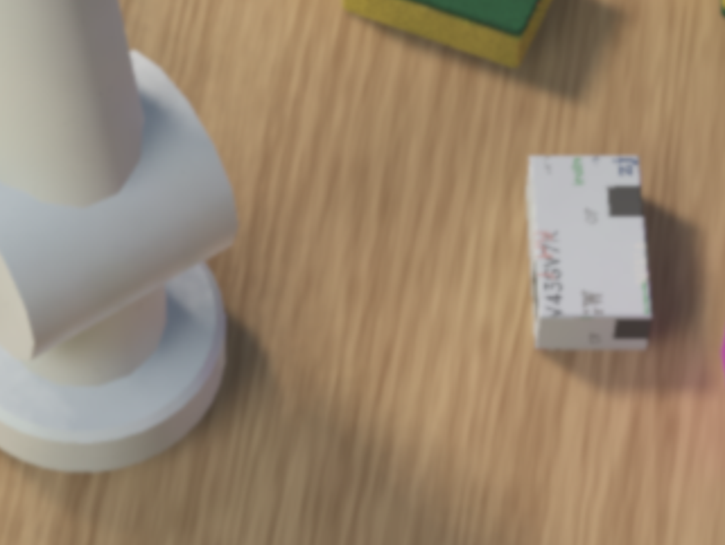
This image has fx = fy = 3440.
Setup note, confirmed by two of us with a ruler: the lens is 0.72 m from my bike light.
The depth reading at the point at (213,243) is 1.54 m.
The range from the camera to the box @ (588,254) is 1.65 m.
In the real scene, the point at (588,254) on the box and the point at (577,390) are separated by 0.06 m, point to point.
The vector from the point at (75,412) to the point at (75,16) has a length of 0.24 m.
